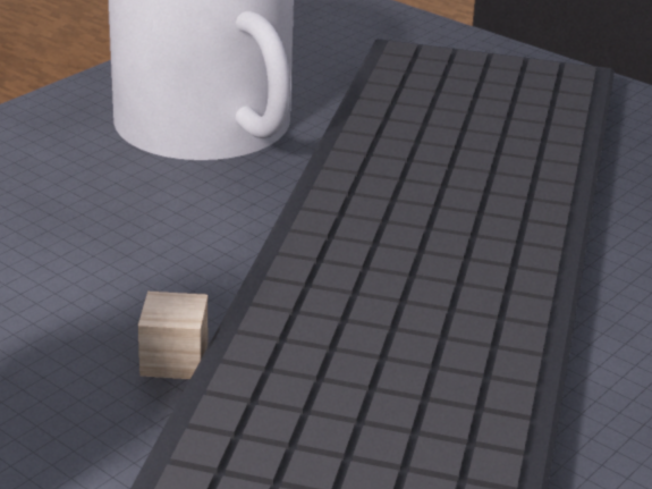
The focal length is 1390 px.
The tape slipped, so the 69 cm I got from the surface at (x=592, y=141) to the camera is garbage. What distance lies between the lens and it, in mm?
669

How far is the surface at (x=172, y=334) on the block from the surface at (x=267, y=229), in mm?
115

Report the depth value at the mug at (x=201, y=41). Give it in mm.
636

